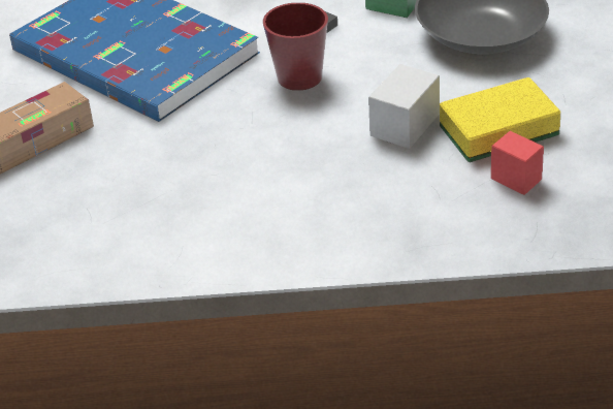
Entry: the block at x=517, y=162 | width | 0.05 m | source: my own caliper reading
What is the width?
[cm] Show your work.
True size = 5.0 cm (from the question)
No estimate is needed, so the answer is 5.0 cm.
